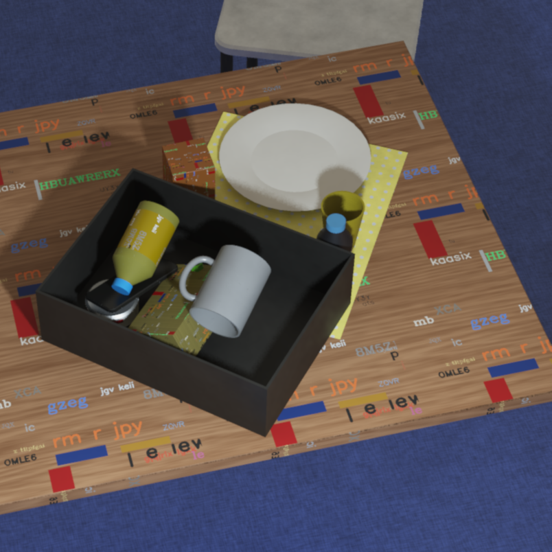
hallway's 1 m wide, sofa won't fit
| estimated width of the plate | 0.26 m |
